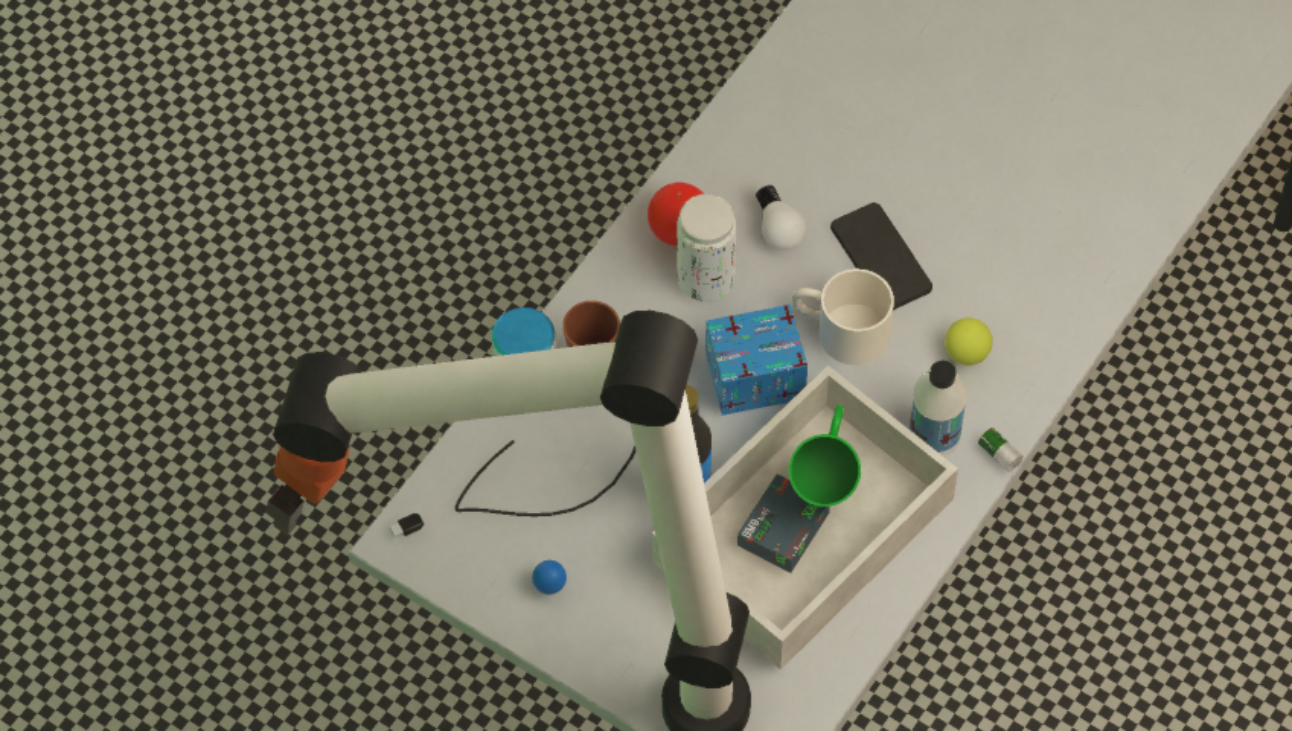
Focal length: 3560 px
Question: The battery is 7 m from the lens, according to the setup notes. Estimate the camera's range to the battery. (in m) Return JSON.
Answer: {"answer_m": 7}

